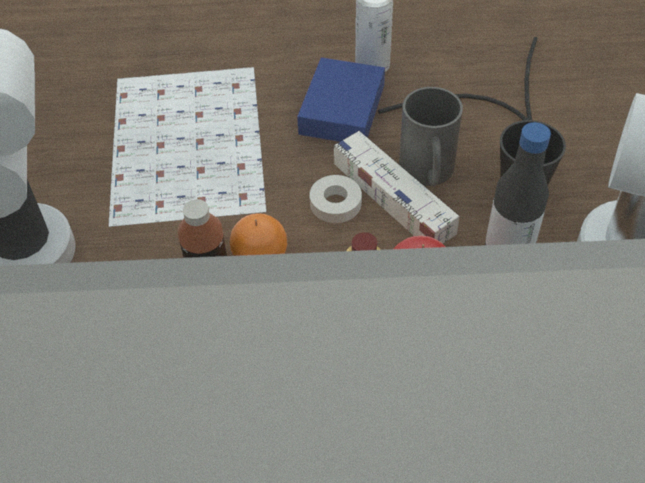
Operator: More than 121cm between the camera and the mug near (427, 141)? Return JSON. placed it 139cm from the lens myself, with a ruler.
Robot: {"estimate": true}
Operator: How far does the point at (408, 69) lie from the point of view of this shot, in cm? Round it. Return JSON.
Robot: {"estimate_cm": 165}
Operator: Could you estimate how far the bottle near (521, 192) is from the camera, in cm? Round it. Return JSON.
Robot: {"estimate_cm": 120}
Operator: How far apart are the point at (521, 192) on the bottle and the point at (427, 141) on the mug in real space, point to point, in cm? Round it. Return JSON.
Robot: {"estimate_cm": 23}
